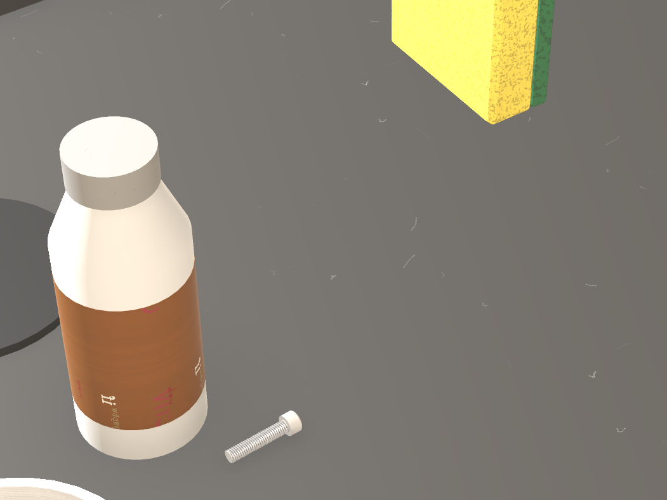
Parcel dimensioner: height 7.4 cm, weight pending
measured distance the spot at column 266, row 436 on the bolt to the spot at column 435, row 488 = 6 cm
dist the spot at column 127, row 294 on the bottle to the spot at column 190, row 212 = 15.1 cm
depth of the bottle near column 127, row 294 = 54.1 cm
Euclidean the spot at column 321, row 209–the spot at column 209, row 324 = 7.7 cm
